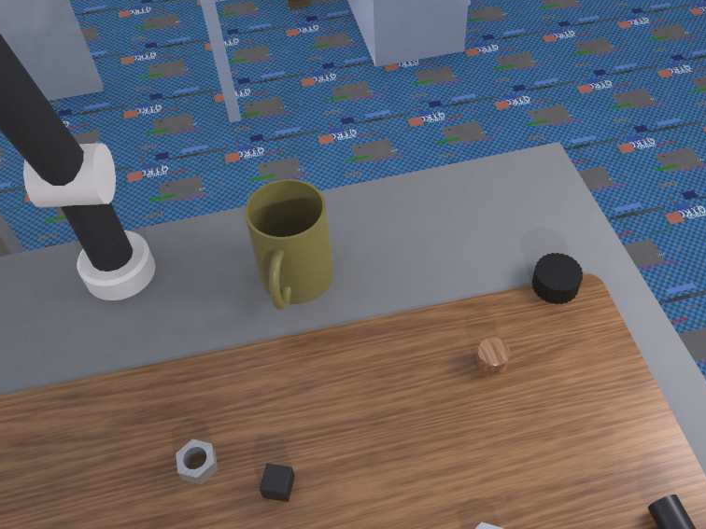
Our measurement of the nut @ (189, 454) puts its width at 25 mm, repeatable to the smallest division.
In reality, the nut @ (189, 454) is 25 mm wide.
